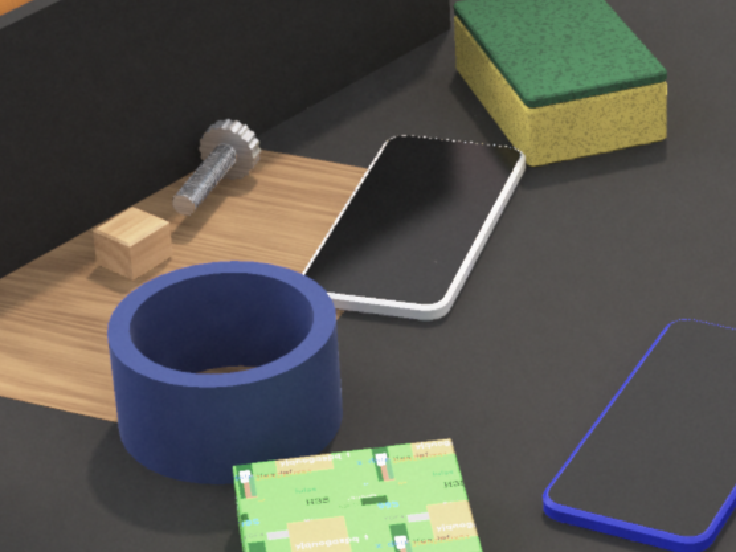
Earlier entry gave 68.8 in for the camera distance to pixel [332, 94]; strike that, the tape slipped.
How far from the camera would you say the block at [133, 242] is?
49.4 in
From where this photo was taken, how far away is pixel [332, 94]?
55.3 in
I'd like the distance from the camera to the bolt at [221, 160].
51.8 in
